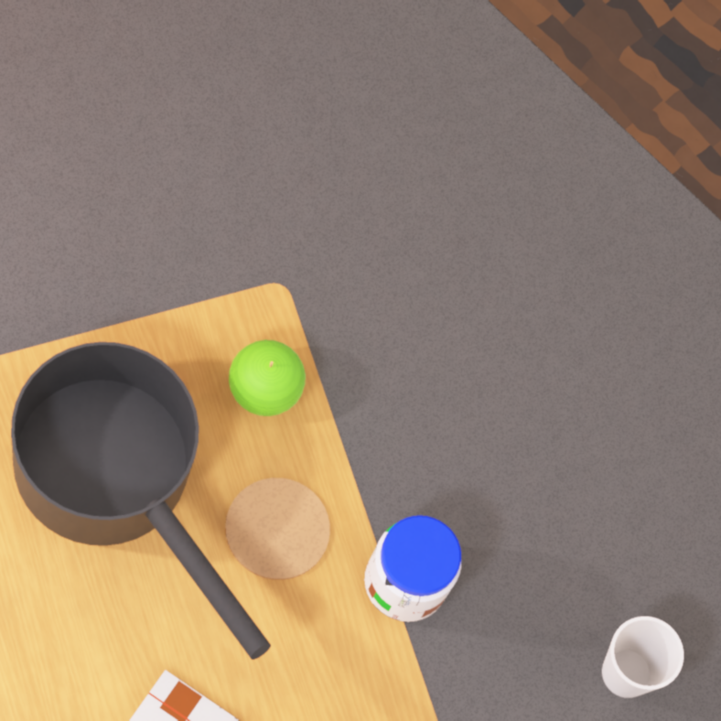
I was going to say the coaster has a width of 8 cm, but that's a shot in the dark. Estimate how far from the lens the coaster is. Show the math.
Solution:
True size ≈ 9.8 cm
Endpoints: (240, 492), (314, 565)
Size in pixels = √((314 − 240)² + (565 − 492)²) = 104 px
Focal length ≈ 2640 px
Distance = focal length × true size ÷ size in pixels = 2640 × 9.8 ÷ 104 = 248.8 cm
